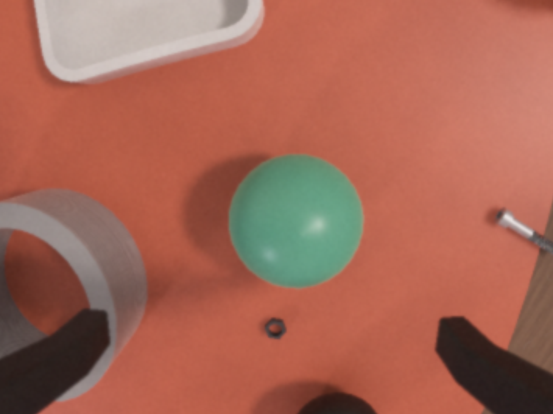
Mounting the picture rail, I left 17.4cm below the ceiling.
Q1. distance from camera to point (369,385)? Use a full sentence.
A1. The camera is separated from point (369,385) by 25.2cm.

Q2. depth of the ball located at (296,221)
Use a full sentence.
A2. The distance between the lens and the ball located at (296,221) is 18cm.

